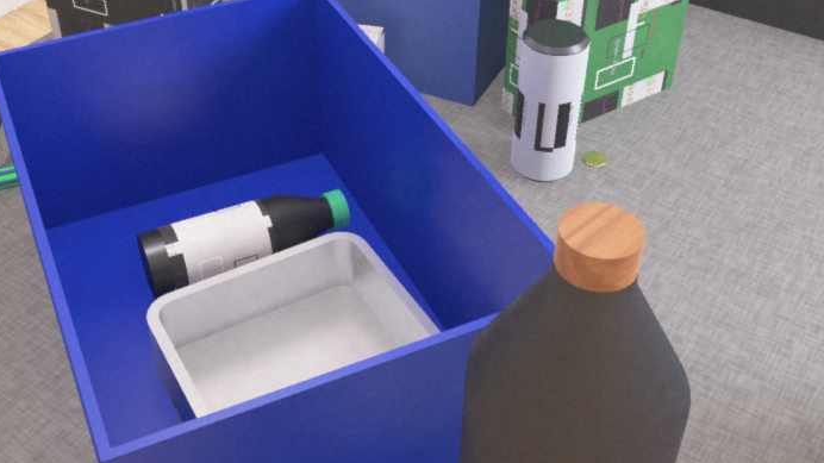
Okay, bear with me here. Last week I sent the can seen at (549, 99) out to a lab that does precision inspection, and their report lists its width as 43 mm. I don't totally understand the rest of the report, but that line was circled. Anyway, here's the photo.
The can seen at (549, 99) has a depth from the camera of 701 mm.
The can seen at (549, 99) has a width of 43 mm.
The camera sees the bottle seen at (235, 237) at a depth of 649 mm.
